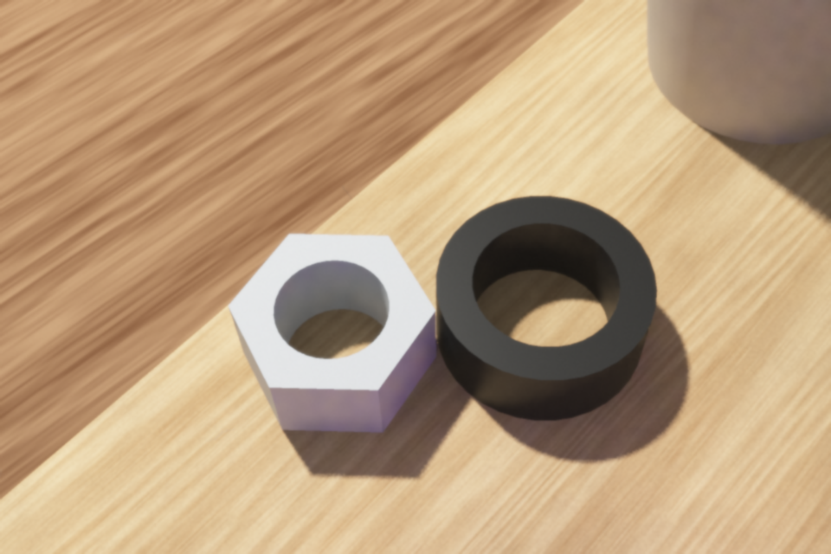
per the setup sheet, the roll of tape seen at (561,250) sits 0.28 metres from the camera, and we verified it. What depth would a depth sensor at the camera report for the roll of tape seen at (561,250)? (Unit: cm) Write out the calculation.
Distance ≈ 28.0 cm (your figure)
No estimate is needed, so the answer is 28.0 cm.
